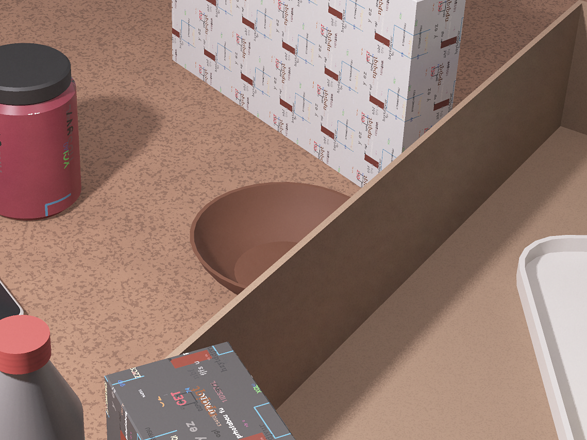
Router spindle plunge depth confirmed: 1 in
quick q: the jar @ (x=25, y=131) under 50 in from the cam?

Yes.

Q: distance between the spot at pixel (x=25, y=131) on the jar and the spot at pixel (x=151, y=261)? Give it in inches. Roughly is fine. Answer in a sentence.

The Euclidean distance from the spot at pixel (x=25, y=131) on the jar to the spot at pixel (x=151, y=261) measures 5 in.

